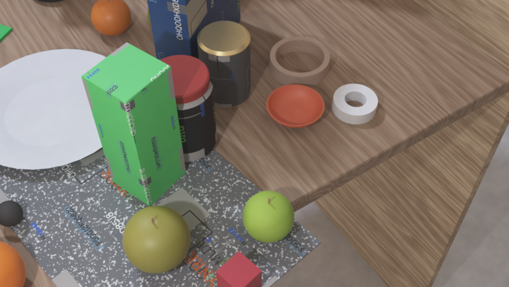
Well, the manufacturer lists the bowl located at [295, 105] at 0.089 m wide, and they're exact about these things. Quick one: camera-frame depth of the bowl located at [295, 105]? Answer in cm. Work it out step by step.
Real size = 8.9 cm (from the question)
Edge pixels: (266, 106), (324, 106)
Size in the image = 324 - 266 = 58 px
Focal length: about 610 px
Depth = focal length * real size / size in the image = 610 * 8.9 / 58 = 93.6 cm
